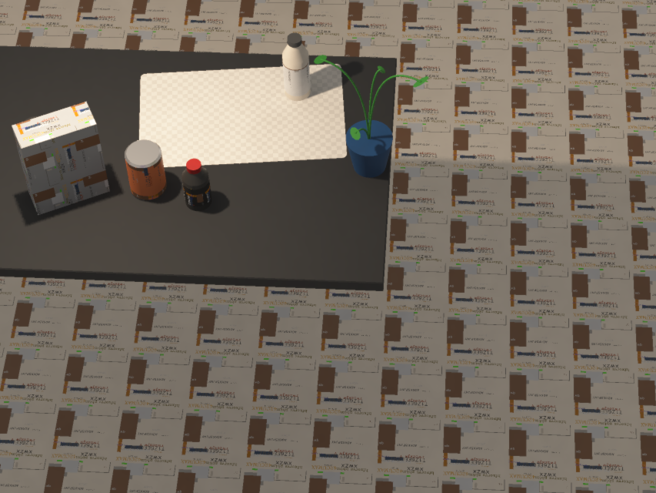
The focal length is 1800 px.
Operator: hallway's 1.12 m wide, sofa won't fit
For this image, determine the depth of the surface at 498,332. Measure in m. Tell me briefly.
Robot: 4.41 m or so.
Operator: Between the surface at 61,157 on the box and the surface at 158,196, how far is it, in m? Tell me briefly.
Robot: My estimate is 0.22 m.
